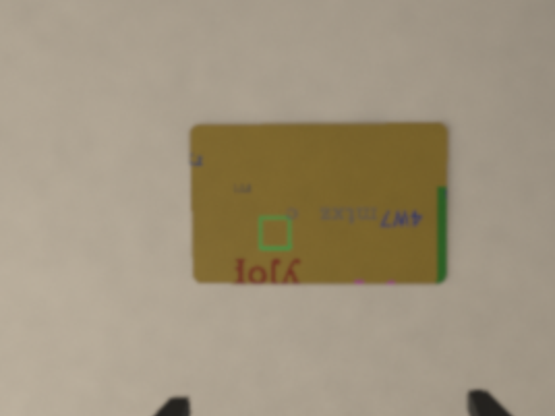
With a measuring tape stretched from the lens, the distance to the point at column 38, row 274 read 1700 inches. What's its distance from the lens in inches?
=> I think there's been a mix-up: it looks like 9.3 inches, not 1700 inches.
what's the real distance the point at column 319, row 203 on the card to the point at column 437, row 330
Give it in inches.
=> Estimated: 2.3 inches.
